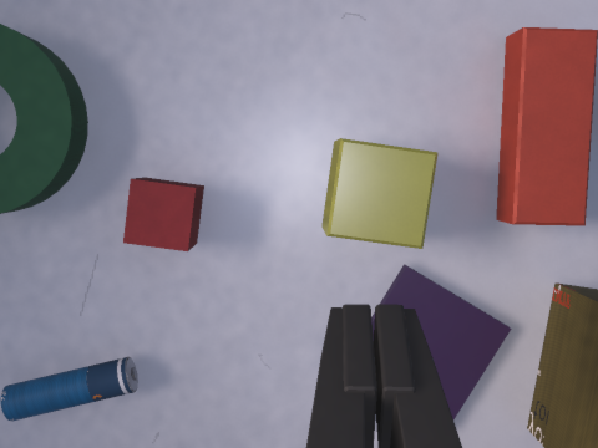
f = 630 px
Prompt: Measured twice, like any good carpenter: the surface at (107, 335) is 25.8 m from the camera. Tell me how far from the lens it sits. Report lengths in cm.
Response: I think there's been a mix-up: it looks like 25.8 cm, not 25.8 m.

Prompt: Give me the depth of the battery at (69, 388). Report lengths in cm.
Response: 24.6 cm

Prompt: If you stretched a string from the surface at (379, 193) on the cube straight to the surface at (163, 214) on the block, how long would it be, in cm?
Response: 7.9 cm

